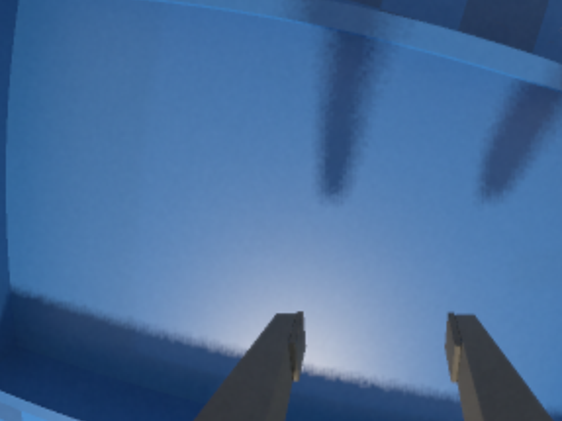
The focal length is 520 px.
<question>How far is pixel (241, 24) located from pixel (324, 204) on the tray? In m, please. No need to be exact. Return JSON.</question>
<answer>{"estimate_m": 0.06}</answer>
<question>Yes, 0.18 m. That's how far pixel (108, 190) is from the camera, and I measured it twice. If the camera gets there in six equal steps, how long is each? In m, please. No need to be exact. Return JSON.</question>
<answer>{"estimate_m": 0.03}</answer>
